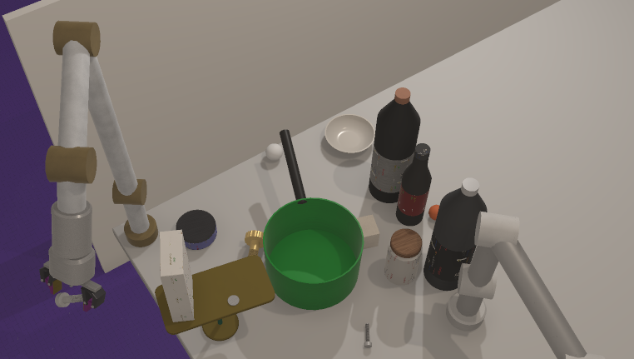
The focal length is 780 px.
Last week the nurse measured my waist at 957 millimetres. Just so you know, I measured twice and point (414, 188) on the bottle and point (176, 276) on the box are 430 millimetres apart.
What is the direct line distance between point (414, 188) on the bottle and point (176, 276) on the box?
430 millimetres.
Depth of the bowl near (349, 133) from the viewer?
~1455 millimetres.
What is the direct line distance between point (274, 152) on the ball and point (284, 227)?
~164 millimetres.
